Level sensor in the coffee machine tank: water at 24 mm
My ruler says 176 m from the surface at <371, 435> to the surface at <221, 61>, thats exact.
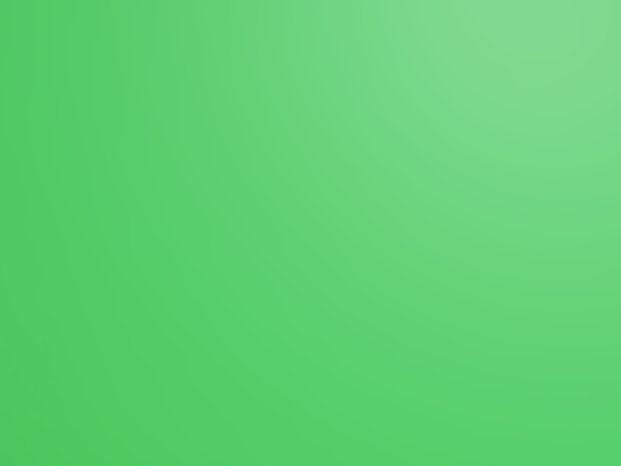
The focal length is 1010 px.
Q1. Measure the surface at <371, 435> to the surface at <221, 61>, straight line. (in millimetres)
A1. It looks closer to 176 mm, so I'd double-check that 176 m.

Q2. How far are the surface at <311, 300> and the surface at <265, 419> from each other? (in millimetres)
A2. 62 mm

